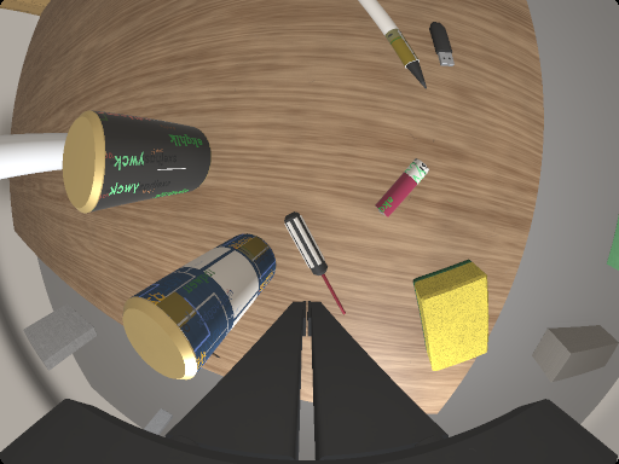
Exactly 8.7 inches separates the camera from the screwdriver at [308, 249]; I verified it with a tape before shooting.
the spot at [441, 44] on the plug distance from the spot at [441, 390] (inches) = 16.7
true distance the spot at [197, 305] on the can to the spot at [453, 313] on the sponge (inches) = 8.2
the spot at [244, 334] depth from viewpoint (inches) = 11.2
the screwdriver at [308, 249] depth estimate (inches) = 8.7
